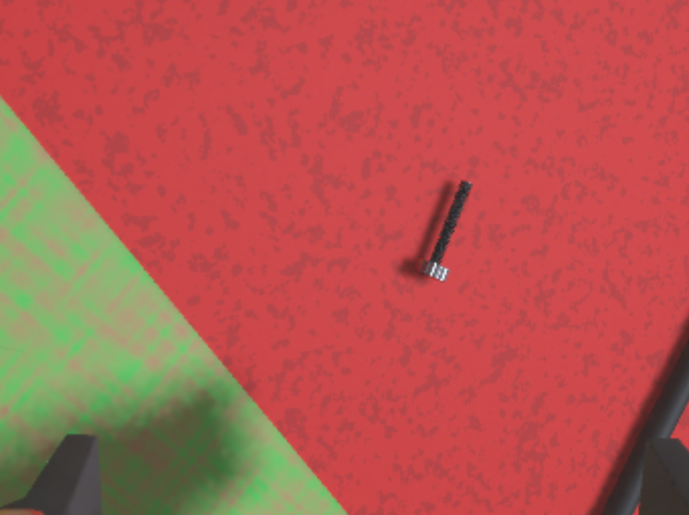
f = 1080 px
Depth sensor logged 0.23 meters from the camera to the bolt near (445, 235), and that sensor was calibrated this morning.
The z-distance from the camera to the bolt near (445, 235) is 0.23 meters.
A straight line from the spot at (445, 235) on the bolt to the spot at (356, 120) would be 0.031 meters long.
